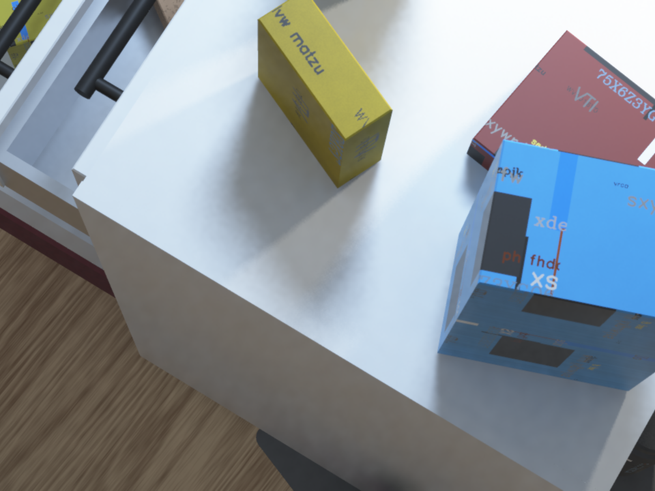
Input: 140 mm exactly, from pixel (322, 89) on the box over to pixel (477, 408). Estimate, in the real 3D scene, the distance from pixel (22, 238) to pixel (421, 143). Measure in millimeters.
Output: 346
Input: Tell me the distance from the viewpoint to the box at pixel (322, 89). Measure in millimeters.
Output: 610
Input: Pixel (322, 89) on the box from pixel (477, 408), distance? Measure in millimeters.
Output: 140
